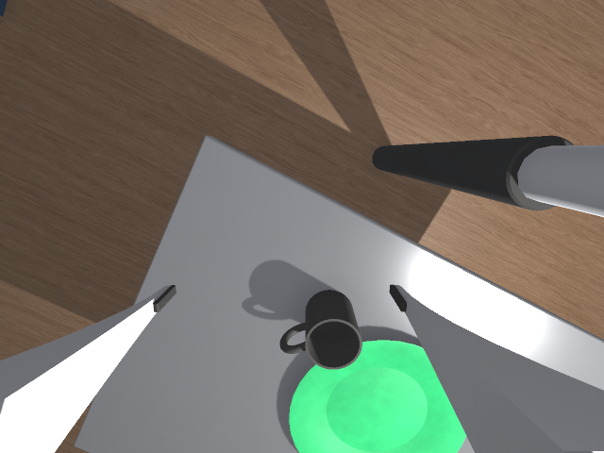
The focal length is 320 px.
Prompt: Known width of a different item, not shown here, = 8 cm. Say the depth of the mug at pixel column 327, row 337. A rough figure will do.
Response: 44 cm

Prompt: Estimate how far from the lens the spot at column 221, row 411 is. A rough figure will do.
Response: 49 cm

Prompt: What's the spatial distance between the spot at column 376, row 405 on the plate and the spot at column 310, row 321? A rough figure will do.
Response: 21 cm

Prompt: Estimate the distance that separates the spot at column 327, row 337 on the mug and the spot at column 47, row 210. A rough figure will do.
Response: 133 cm

